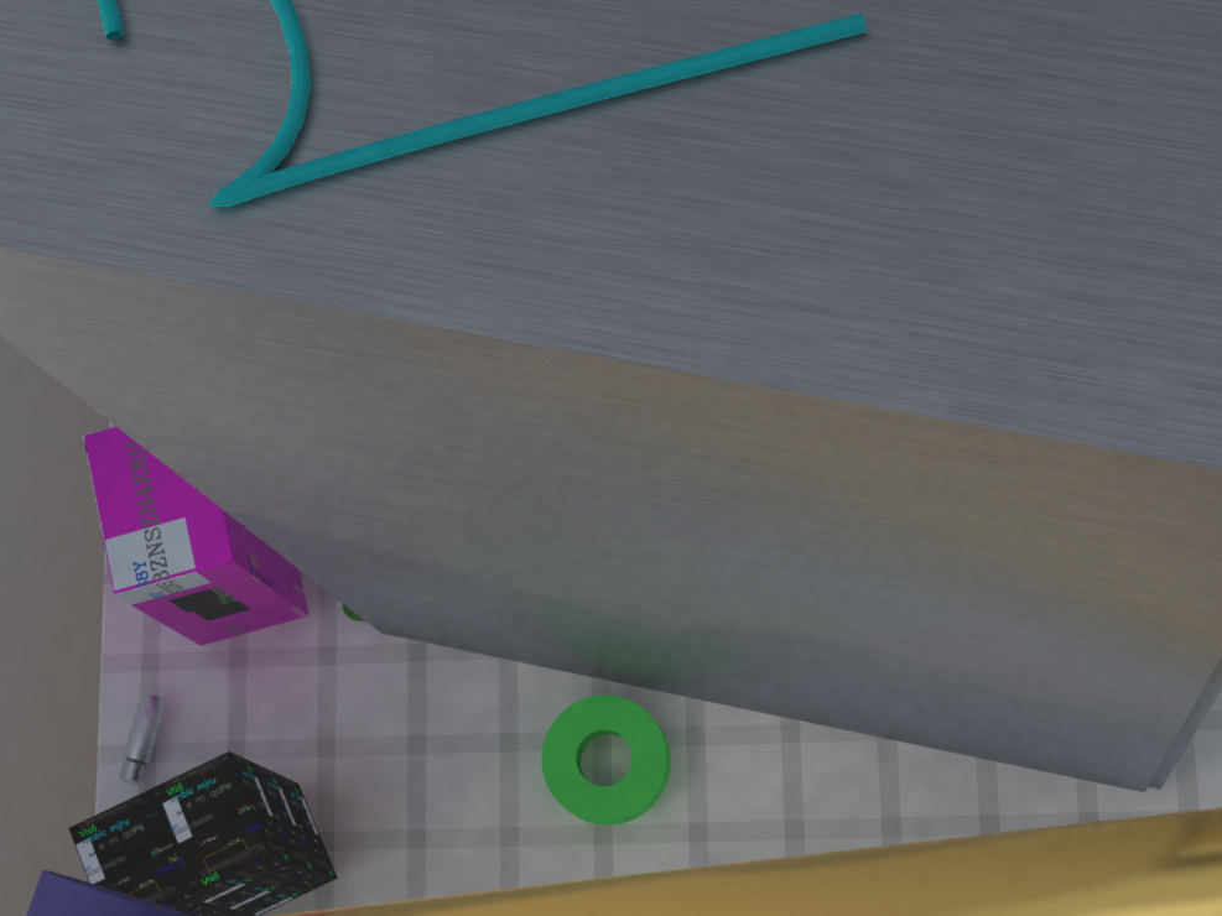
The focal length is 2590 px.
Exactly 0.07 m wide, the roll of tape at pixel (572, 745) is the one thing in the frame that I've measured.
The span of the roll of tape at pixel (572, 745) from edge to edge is 0.07 m.
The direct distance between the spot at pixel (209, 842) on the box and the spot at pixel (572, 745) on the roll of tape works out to 0.22 m.
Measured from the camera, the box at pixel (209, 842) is 1.29 m away.
